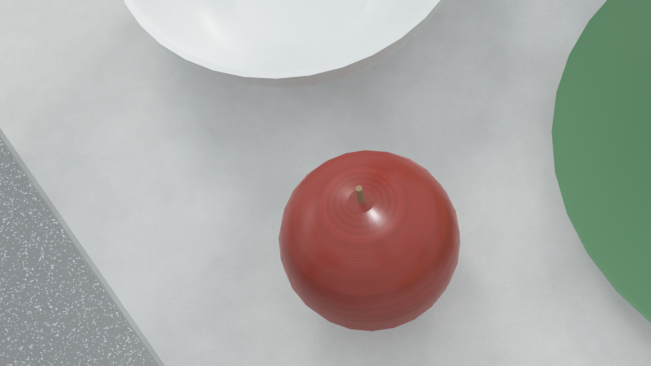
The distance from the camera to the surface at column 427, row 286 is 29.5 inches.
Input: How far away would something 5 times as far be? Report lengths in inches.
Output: 147.5
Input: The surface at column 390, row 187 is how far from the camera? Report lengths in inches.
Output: 29.4
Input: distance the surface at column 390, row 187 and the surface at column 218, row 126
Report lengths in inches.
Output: 6.7
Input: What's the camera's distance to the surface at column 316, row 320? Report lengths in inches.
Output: 31.9
